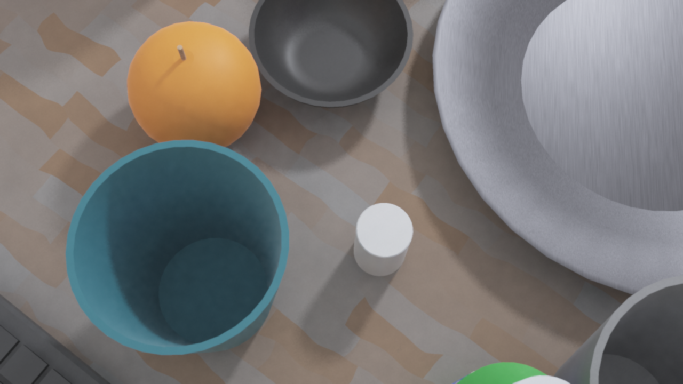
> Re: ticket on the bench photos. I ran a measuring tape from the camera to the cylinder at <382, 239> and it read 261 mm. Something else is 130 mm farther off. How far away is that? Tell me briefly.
That comes to 391 mm.
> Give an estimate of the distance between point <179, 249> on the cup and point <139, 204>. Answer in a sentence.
The Euclidean distance from point <179, 249> on the cup to point <139, 204> measures 44 mm.
